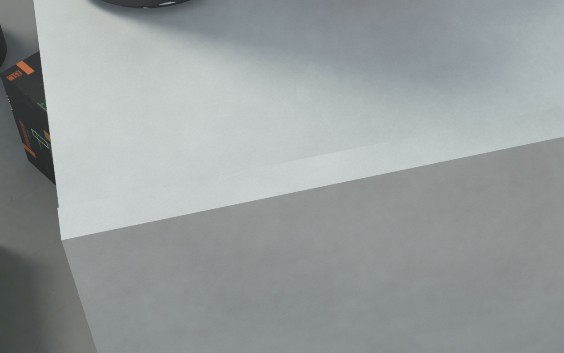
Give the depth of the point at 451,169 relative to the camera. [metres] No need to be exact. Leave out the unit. 0.37
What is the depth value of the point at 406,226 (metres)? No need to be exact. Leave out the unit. 0.39
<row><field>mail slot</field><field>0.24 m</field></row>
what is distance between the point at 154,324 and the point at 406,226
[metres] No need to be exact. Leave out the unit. 0.11
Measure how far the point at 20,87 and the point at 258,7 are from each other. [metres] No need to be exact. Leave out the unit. 0.3
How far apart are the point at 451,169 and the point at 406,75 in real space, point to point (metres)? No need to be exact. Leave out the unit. 0.05
